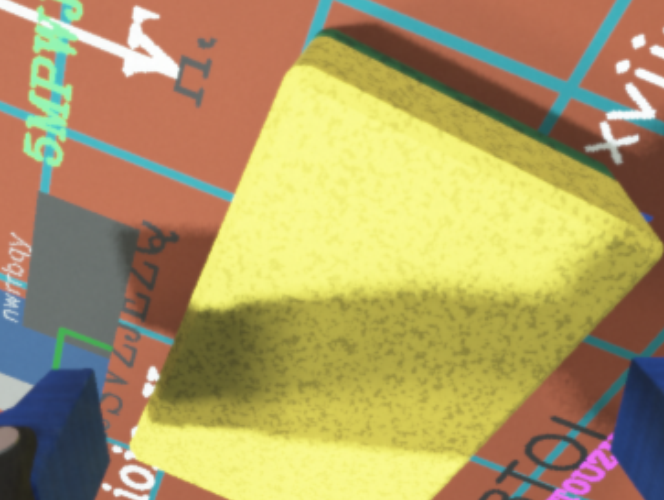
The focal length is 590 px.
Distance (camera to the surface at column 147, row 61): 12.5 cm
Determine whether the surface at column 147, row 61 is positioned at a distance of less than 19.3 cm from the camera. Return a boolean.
True
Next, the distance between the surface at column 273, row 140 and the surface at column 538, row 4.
Straight line: 5.8 cm.
